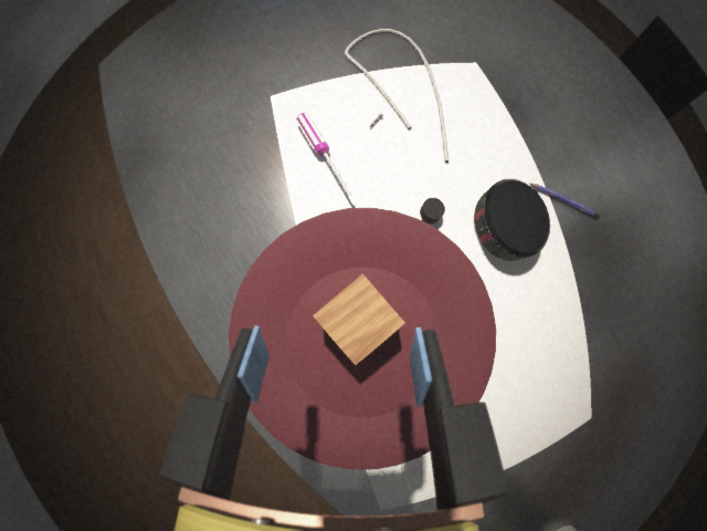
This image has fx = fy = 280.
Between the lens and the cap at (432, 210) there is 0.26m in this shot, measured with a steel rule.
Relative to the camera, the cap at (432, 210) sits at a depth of 0.26m.
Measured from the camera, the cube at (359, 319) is 0.21m away.
